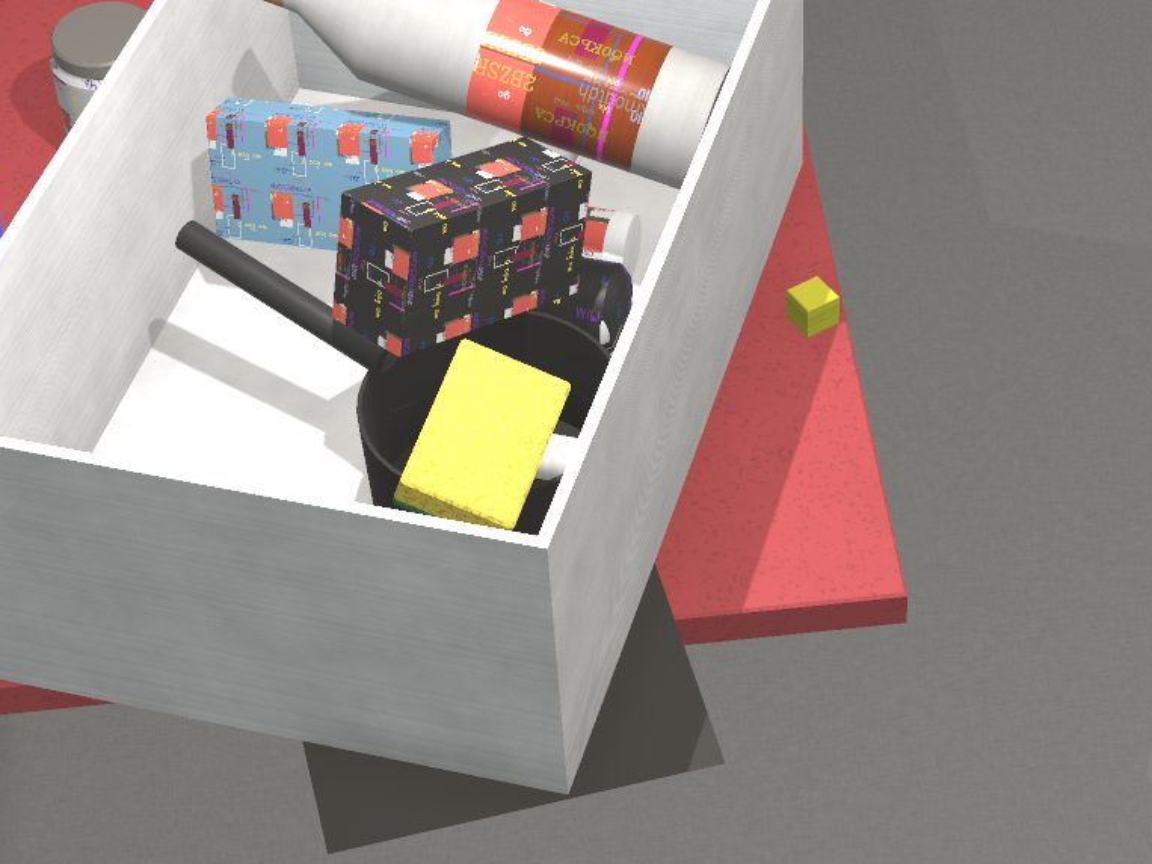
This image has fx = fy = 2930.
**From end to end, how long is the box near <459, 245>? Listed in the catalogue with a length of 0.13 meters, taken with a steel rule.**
0.13 meters.

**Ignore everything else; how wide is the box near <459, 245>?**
Roughly 0.08 meters.

